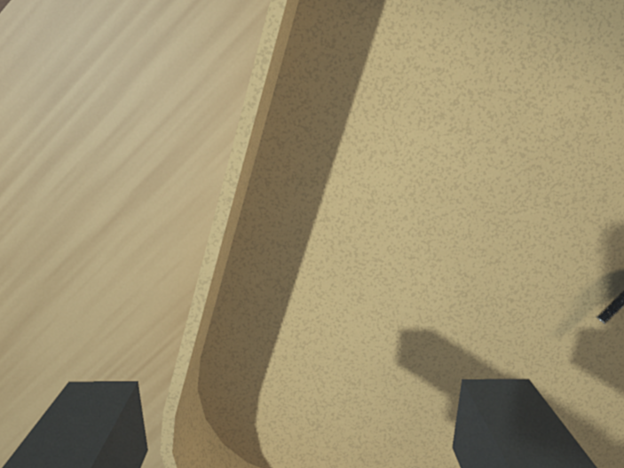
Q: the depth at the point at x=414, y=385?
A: Approx. 20.8 cm
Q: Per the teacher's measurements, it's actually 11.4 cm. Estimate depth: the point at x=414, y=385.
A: 11.4 cm
